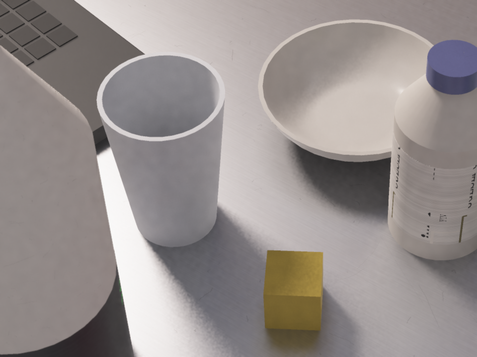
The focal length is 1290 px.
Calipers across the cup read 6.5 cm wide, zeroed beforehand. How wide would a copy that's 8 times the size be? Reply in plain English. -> It works out to 52 cm.
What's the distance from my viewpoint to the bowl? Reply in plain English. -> The bowl has a depth from the camera of 87.6 cm.
